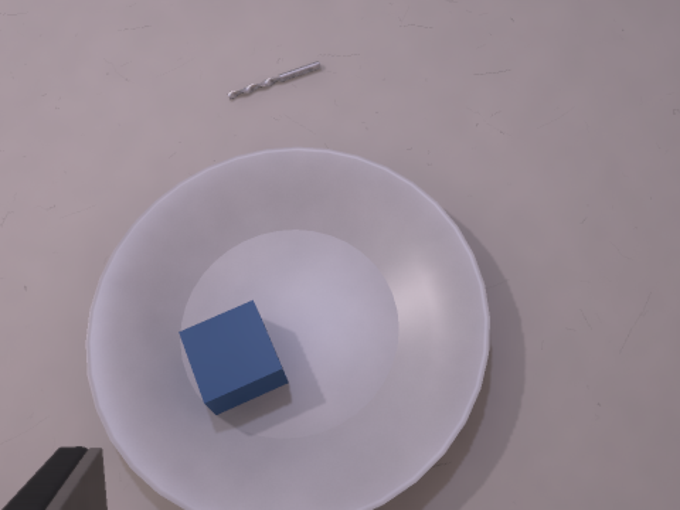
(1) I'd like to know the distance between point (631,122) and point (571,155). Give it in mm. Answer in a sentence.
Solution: The vector from point (631,122) to point (571,155) has a length of 44 millimeters.
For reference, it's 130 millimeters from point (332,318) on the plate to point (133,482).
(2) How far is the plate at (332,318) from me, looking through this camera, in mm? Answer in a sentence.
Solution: The camera depth at the plate at (332,318) is 358 millimeters.
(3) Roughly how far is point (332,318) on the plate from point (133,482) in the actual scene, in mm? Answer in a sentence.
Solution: The Euclidean distance from point (332,318) on the plate to point (133,482) measures 130 millimeters.
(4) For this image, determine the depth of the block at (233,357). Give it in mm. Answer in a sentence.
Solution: The distance from the camera to the block at (233,357) is 325 millimeters.
